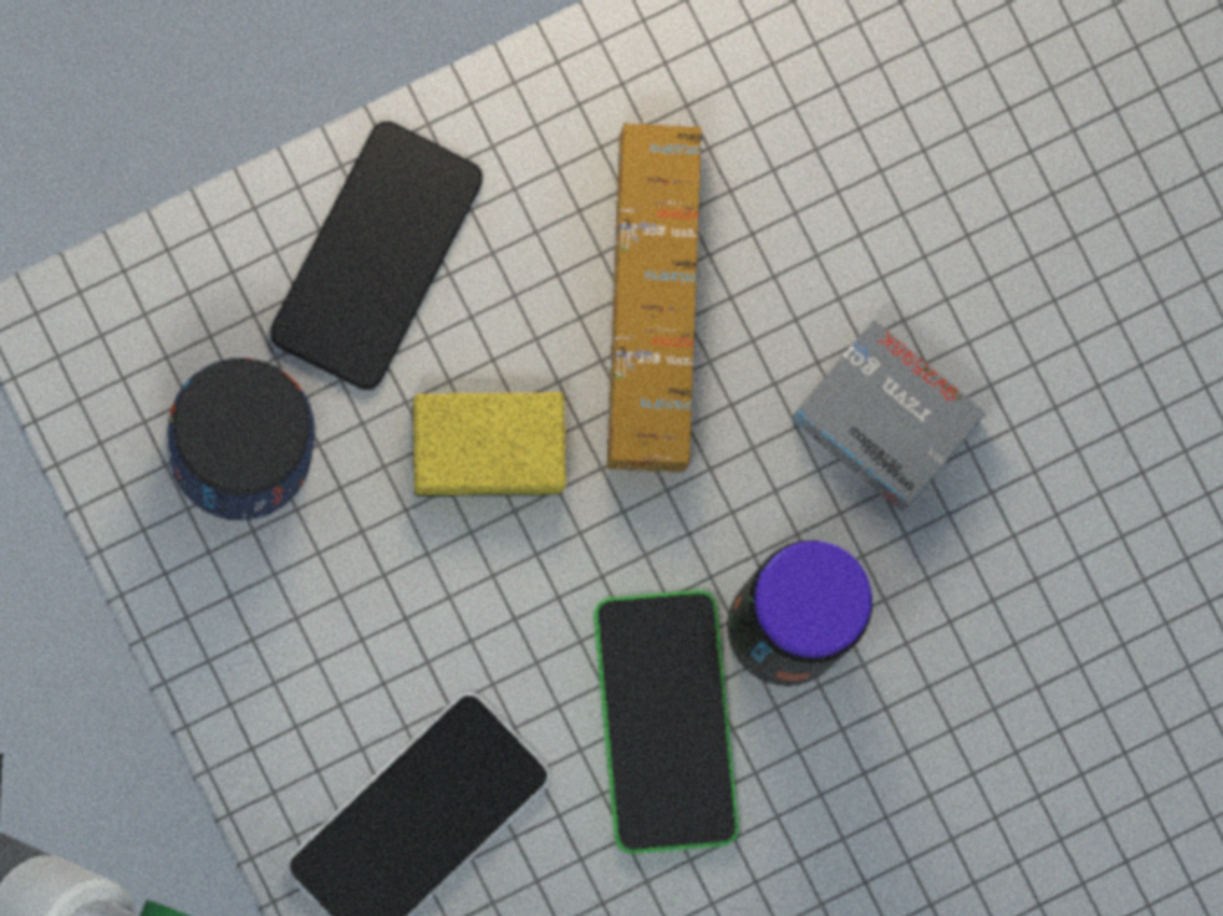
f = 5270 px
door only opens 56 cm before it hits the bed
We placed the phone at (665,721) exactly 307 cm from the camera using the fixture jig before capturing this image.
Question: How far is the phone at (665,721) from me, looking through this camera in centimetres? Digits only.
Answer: 307

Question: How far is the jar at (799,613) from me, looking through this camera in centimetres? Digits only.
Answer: 294

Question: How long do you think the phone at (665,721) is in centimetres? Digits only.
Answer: 15

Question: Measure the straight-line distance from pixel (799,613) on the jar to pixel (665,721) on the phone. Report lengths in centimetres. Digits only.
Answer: 16

